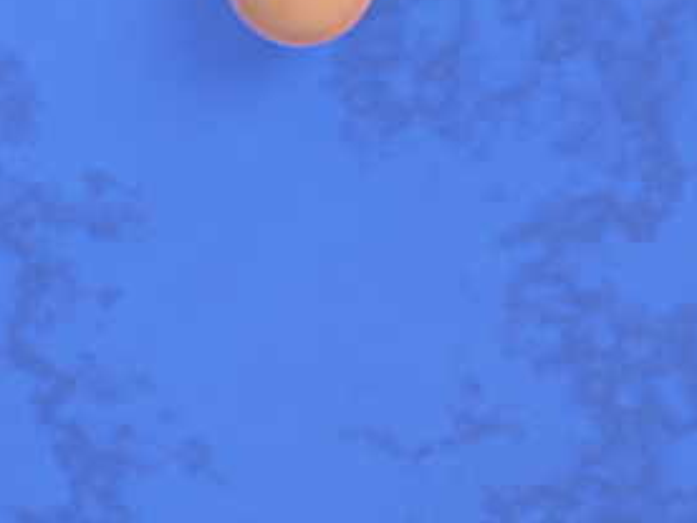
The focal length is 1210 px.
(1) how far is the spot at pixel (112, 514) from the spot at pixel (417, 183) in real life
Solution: 9.2 centimetres
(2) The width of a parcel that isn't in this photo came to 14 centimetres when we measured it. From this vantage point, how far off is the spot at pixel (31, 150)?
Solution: 21.8 centimetres
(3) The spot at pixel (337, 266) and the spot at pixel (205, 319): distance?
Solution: 2.7 centimetres
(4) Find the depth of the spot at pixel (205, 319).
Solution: 23.2 centimetres
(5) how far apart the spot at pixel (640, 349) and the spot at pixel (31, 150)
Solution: 12.2 centimetres
